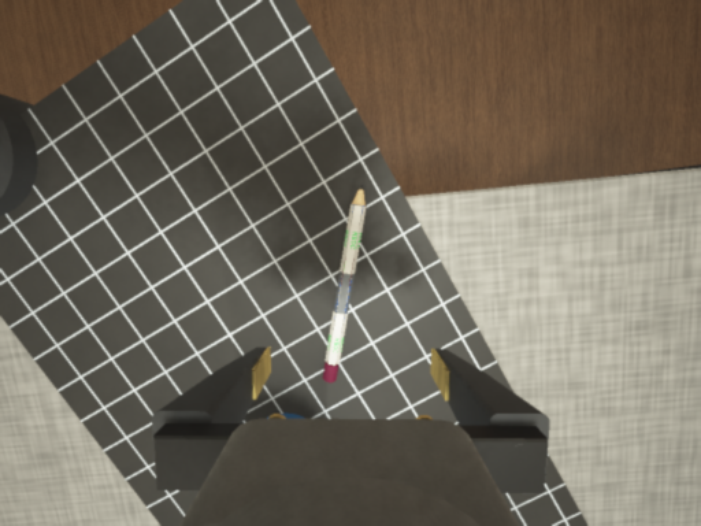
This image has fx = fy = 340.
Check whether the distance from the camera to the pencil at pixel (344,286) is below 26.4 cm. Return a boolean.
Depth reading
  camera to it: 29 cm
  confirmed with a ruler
False
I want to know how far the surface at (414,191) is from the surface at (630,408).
About 109.3 cm.
